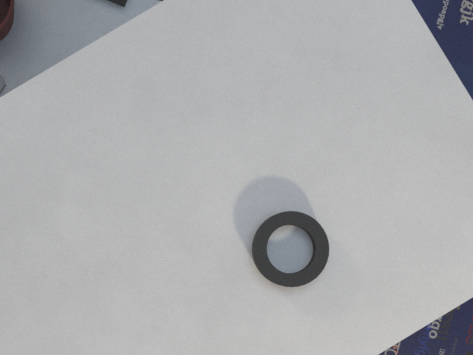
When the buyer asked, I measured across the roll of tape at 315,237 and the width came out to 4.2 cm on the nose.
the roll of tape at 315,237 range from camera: 74.8 cm.
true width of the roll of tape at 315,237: 4.2 cm.
